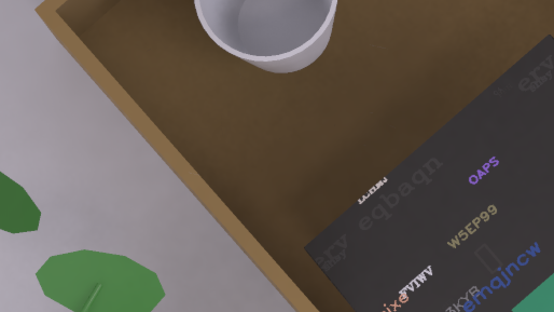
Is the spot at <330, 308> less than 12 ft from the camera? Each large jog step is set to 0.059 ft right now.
Yes
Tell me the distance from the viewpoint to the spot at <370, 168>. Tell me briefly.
9.5 ft from the camera.
